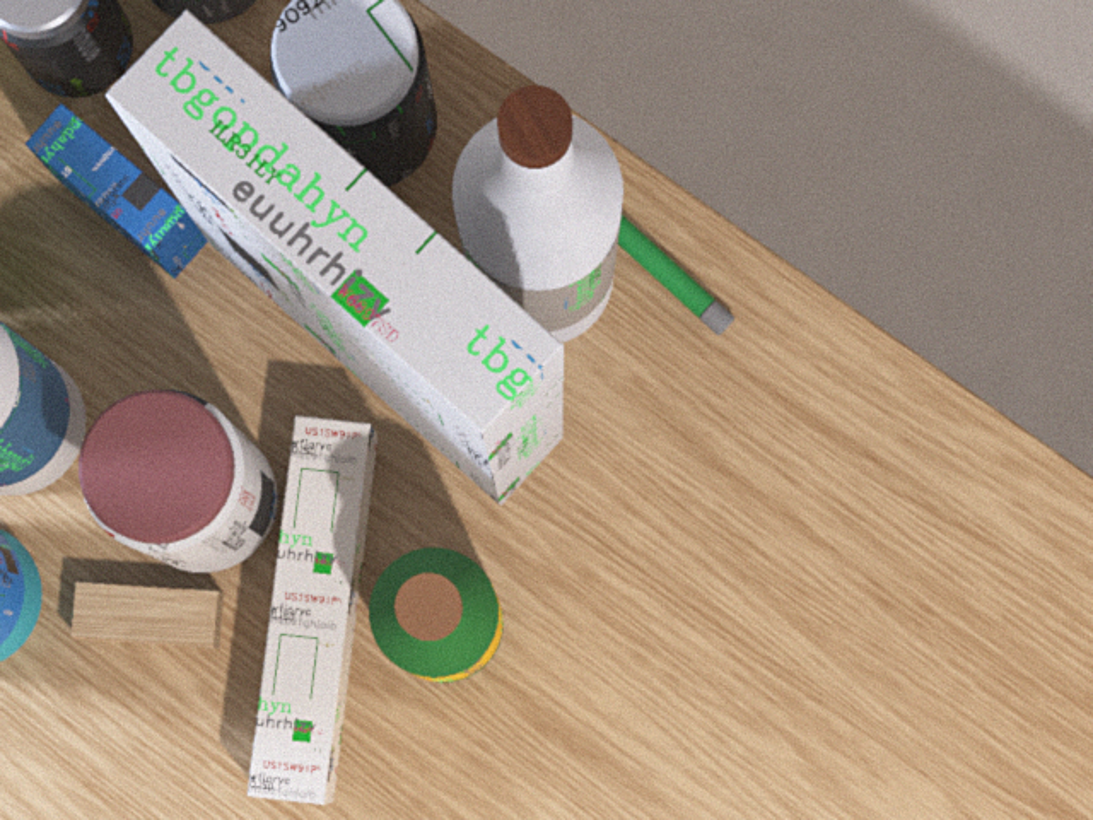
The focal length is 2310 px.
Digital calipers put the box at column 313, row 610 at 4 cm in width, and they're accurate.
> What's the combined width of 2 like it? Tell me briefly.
Going by the figure you gave, it's 8 cm.
